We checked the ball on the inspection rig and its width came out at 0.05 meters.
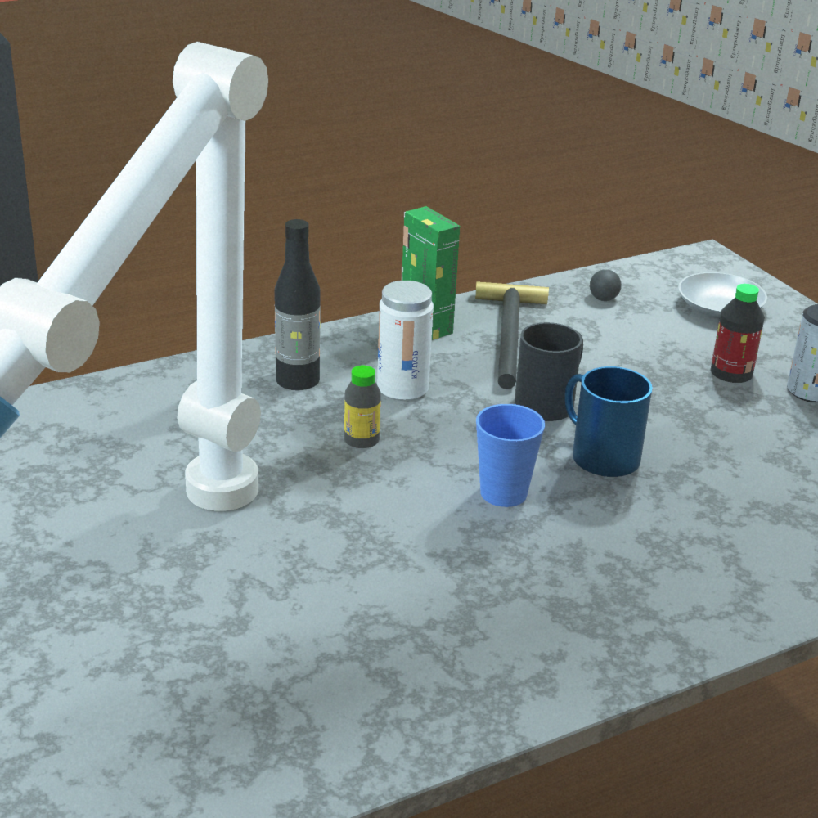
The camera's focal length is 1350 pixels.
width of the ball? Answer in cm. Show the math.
True size = 5.0 cm (from the question)
Answer: 5.0 cm
